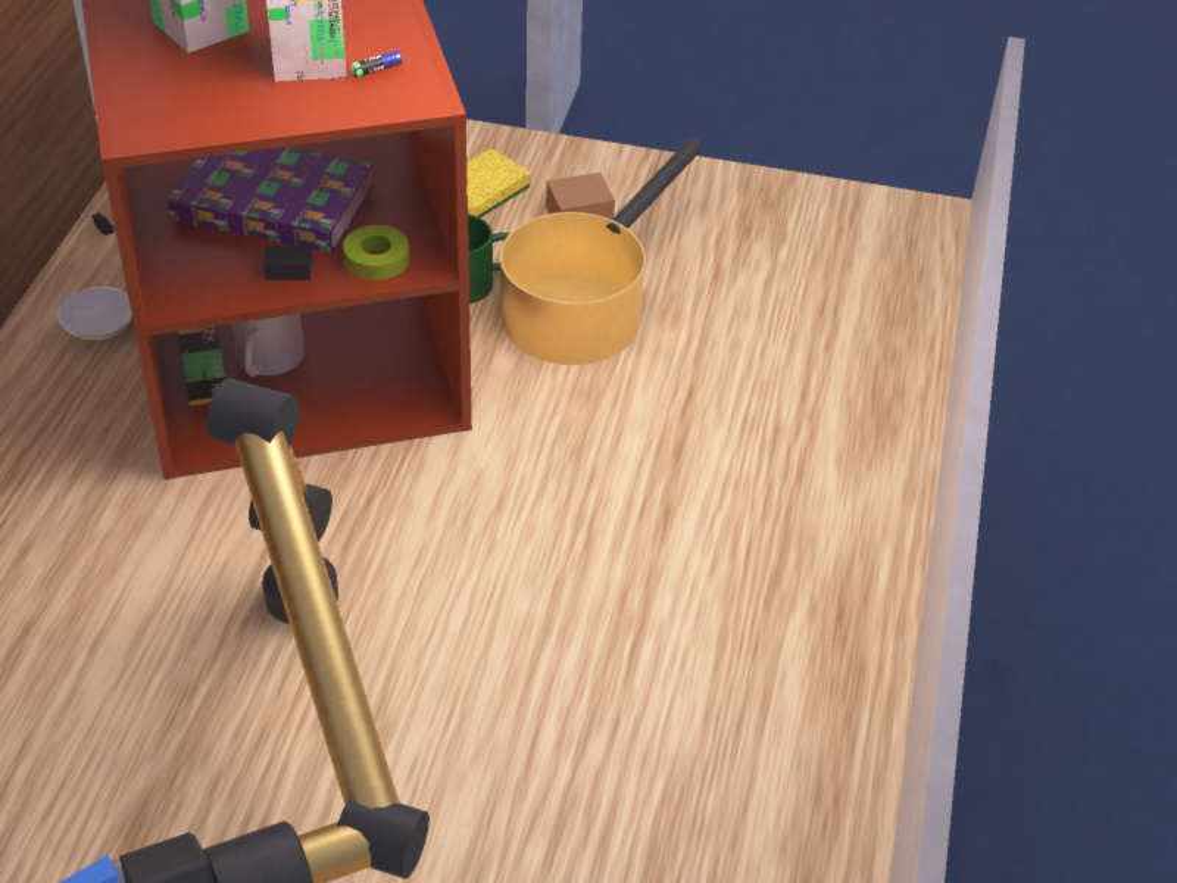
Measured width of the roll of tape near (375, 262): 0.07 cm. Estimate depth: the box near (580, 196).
2.23 metres
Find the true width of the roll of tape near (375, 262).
About 0.07 metres, going by the photo. Is 0.07 cm a typo?
